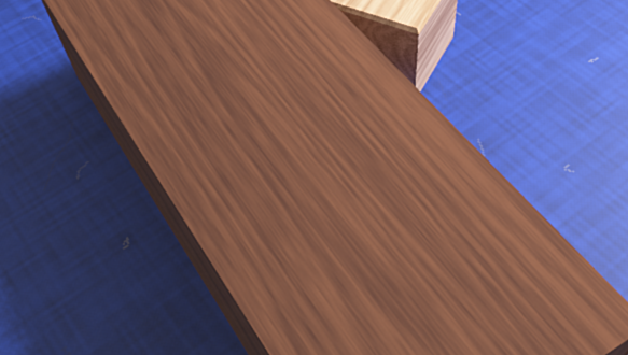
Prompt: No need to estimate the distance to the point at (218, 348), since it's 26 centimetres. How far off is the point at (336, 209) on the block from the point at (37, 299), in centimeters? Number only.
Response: 12.5

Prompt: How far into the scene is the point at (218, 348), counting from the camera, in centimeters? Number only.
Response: 26

